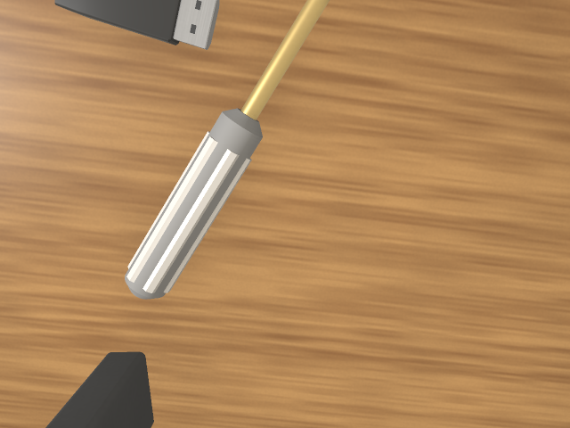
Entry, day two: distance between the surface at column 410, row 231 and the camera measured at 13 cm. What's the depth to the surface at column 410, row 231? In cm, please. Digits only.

13

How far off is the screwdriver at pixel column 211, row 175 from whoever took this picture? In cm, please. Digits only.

11.7

